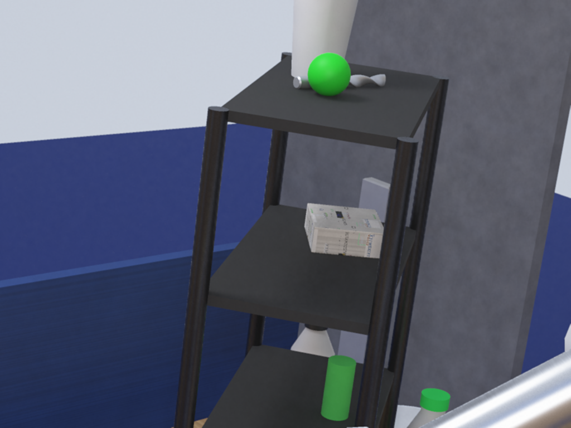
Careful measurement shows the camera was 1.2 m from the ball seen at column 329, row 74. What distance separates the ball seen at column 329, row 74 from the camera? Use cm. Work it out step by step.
Distance from the camera ≈ 120.0 cm (from the question)
So the depth is 120.0 cm.
